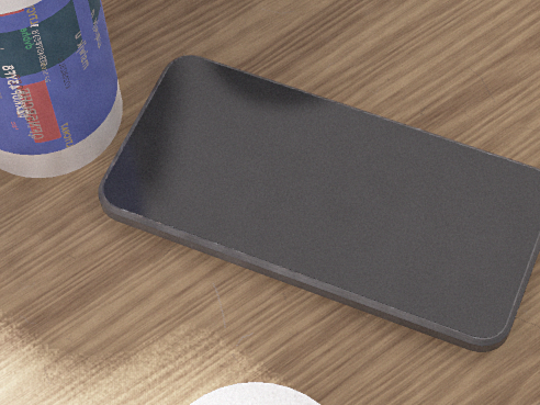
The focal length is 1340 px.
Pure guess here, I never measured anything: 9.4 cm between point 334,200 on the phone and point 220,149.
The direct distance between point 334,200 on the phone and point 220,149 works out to 4.4 cm.
